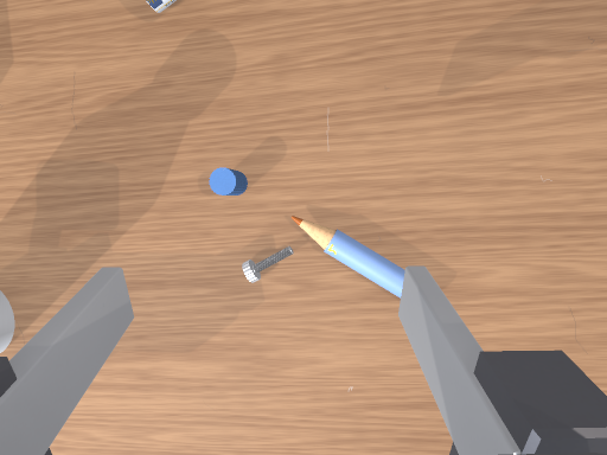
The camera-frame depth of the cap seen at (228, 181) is 7.7 in.
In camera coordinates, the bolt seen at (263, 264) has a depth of 8.4 in.
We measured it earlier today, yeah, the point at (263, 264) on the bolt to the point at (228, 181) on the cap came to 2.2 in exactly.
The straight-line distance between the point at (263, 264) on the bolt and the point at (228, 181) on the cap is 2.2 in.
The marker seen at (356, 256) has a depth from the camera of 7.8 in.
